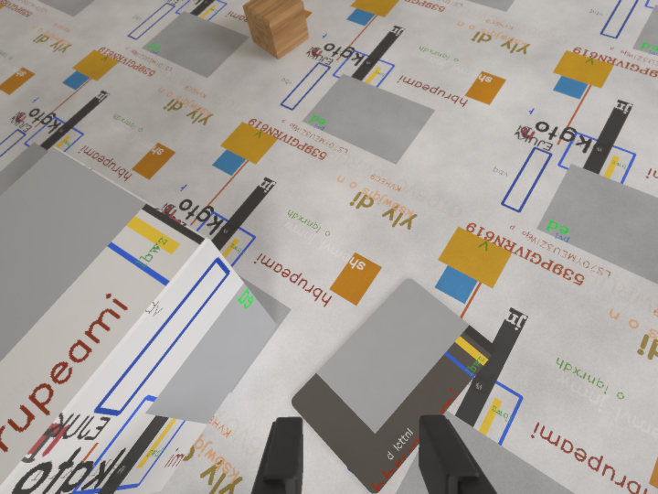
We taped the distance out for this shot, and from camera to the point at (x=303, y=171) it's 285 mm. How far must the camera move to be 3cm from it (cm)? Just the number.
25.5

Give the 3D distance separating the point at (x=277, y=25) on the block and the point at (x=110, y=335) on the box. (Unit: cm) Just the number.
27.1

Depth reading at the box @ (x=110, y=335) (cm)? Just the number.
12.9

